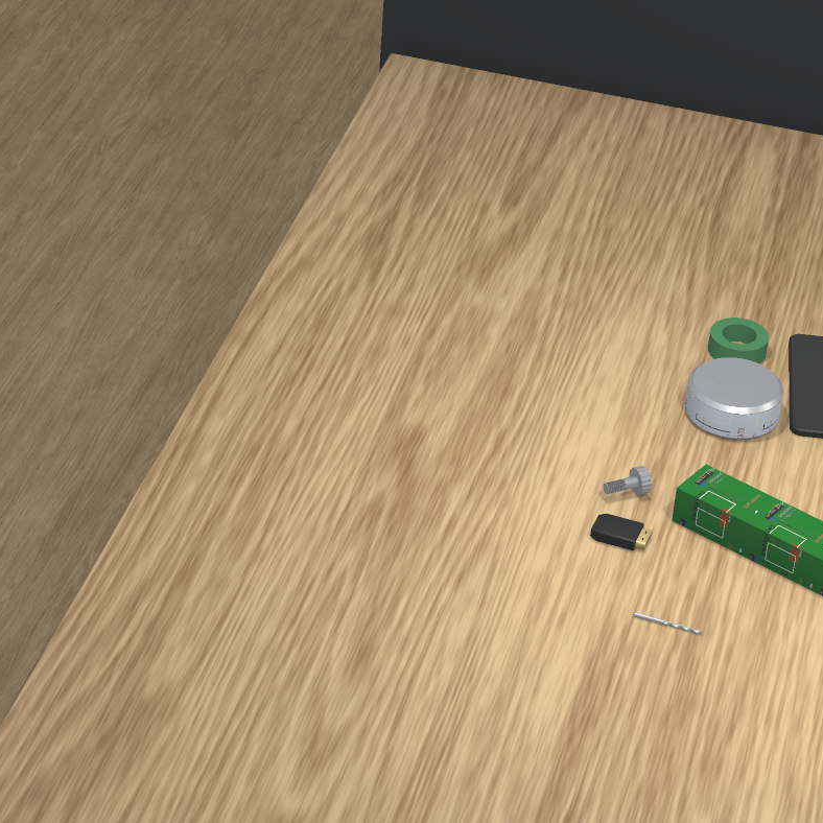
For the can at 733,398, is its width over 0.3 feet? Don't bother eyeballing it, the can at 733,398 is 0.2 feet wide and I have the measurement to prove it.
no

